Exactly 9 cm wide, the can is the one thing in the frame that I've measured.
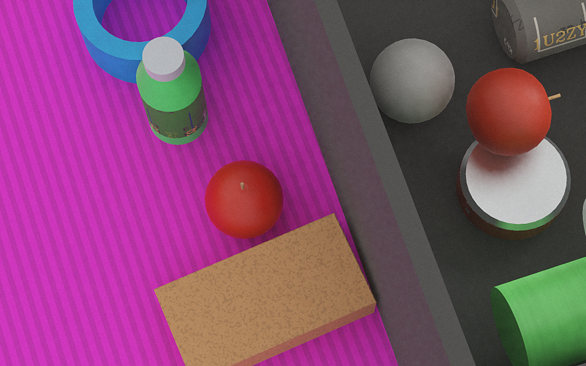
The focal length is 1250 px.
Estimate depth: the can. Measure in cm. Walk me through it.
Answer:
Actual size: about 9.0 cm (given)
Opposite edges: (456, 192), (570, 186)
Apparent size = sqrt((570 - 456)^2 + (192 - 186)^2) = 114 px
Distance from the camera = focal length * actual size / apparent size = 1250 * 9.0 / 114 = 98.7 cm
